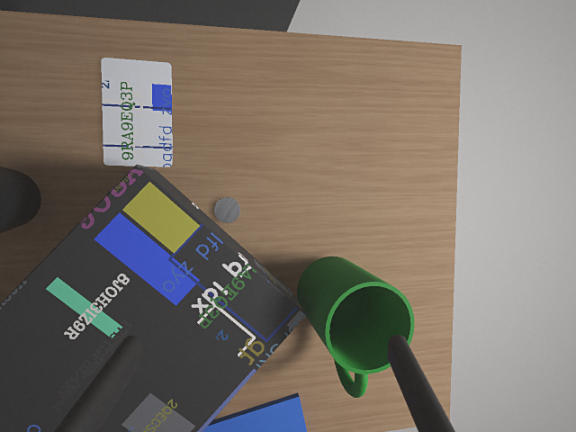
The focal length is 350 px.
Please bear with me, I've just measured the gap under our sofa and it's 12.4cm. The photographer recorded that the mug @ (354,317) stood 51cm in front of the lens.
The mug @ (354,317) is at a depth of 51cm.
